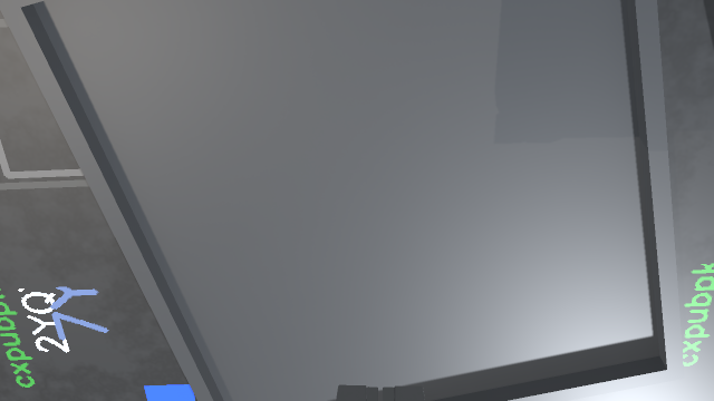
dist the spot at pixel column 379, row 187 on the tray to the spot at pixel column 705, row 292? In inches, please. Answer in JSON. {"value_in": 4.9}
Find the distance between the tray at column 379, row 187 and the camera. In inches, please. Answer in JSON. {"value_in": 9.2}
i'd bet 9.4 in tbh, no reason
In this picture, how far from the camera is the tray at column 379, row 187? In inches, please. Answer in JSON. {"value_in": 9.2}
